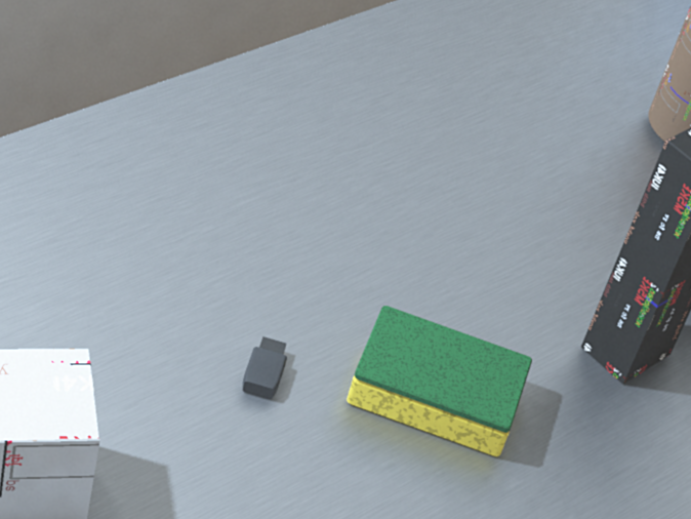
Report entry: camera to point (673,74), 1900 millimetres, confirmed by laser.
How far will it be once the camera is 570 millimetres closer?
That would be 1330 millimetres.
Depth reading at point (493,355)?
The camera is 1624 millimetres from point (493,355).
